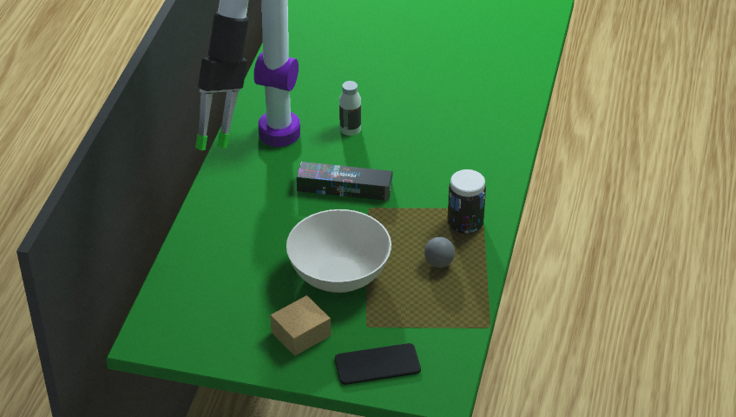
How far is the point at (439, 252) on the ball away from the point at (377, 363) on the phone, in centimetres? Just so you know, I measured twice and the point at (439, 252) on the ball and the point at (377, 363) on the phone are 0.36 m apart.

36

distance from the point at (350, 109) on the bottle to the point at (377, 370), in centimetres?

89

